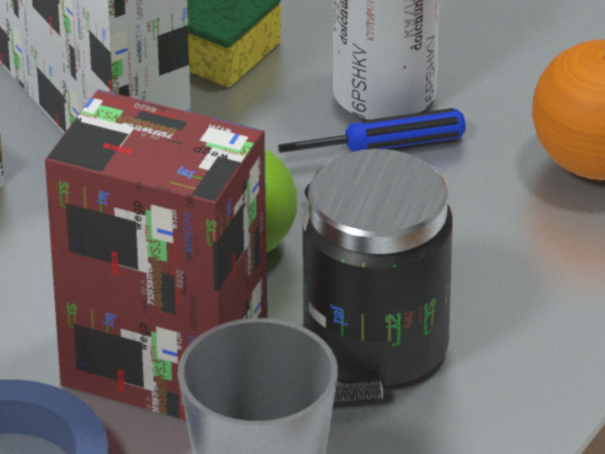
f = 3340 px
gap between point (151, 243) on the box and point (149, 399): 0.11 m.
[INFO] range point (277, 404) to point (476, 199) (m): 0.27
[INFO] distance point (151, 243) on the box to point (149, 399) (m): 0.11
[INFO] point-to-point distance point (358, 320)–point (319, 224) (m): 0.06
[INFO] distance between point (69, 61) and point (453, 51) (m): 0.25
